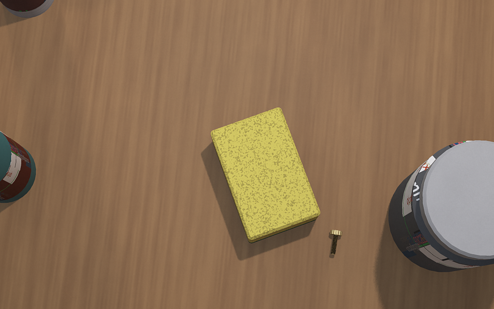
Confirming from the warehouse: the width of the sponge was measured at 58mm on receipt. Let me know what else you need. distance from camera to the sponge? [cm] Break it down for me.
True size ≈ 5.8 cm, as given
Edge pixels: (229, 188), (301, 161)
Size in the image = √((301 - 229)² + (188 - 161)²) = 77 px
Focal length ≈ 840 px
Distance from the camera = focal length × true size / size in the image = 840 × 5.8 / 77 = 63.3 cm
